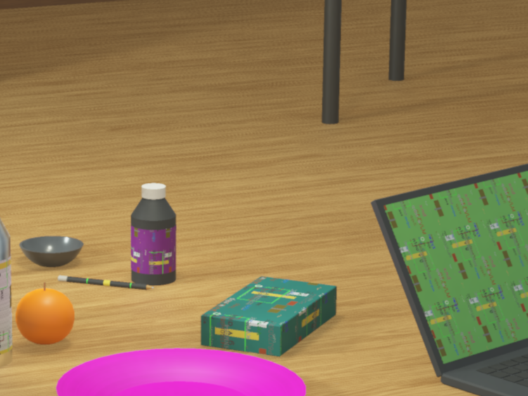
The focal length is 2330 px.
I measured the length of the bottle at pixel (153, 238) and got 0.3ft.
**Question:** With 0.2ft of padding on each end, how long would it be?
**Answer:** 0.7ft

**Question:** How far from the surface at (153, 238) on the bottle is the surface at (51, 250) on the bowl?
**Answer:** 0.5ft

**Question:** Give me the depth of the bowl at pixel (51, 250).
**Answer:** 7.2ft

